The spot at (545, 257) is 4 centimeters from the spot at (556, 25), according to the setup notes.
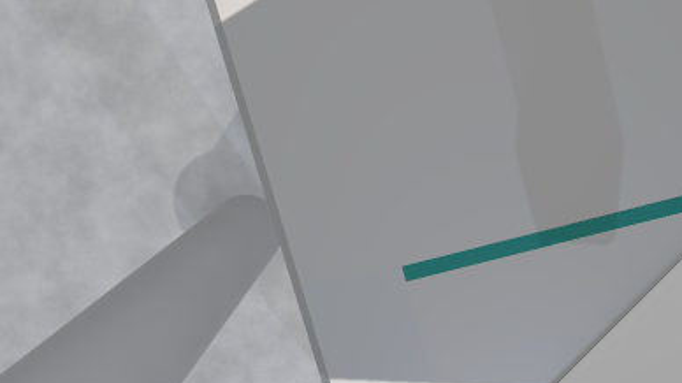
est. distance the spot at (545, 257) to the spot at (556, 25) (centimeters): 4
